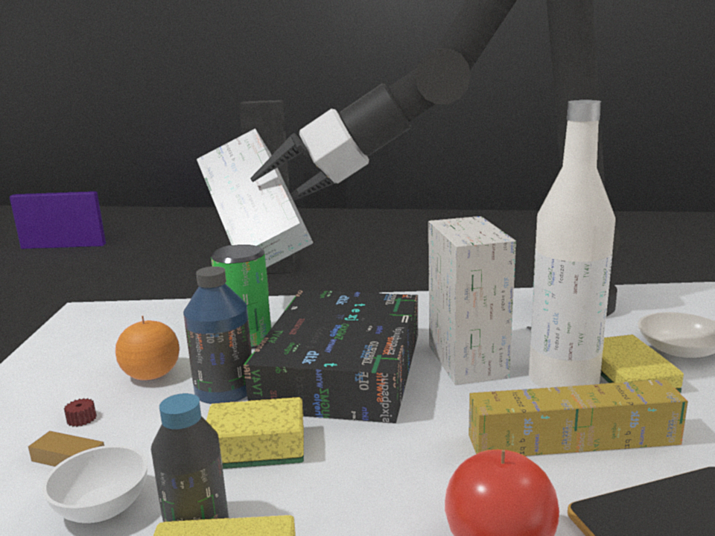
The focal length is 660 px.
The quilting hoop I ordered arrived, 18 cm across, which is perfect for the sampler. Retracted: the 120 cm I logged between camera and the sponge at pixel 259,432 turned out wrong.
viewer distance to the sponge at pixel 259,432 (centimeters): 59
